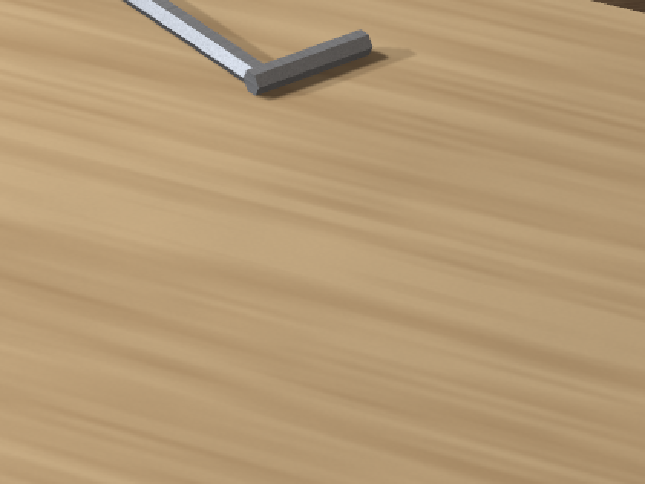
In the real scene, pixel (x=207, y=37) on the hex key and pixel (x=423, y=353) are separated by 112 mm, point to point.
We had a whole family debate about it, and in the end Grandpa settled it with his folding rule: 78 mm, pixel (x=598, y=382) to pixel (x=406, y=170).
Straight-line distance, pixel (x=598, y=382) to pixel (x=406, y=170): 78 mm.
